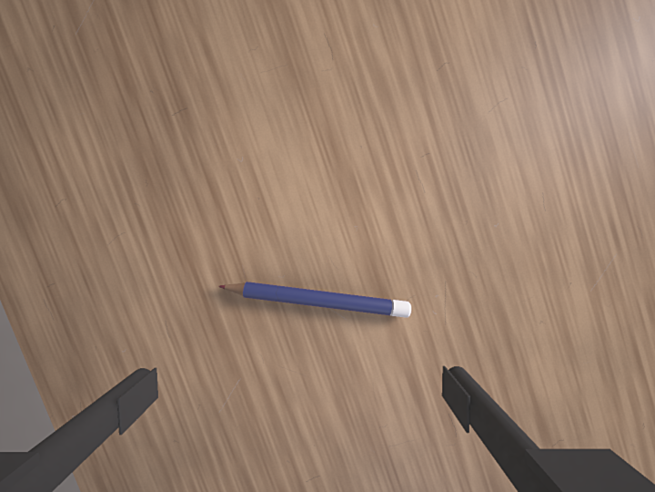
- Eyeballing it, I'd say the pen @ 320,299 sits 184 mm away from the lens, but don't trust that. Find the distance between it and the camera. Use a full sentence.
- Seen from the camera, the pen @ 320,299 lies at a depth of 155 mm.
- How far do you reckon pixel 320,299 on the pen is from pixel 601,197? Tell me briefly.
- Straight-line distance, pixel 320,299 on the pen to pixel 601,197: 167 mm.
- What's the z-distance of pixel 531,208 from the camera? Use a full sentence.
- Along the camera's viewing axis, pixel 531,208 is 160 mm out.
